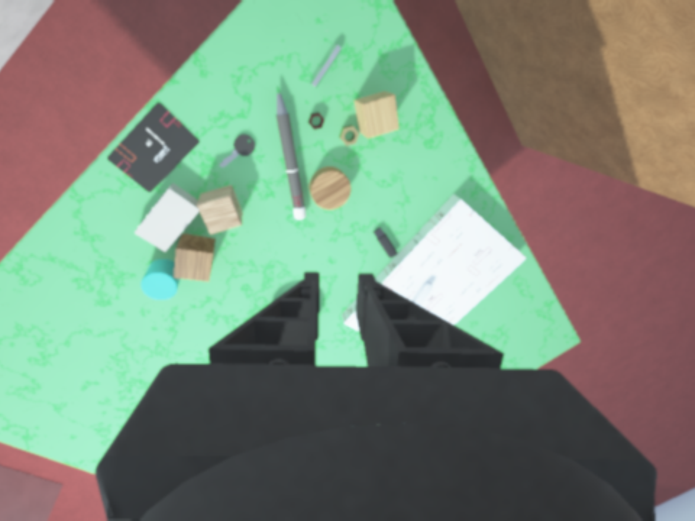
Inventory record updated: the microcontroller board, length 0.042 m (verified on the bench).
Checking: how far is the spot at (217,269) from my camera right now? Approximately 0.457 m.
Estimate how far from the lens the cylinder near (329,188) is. Approximately 0.415 m.
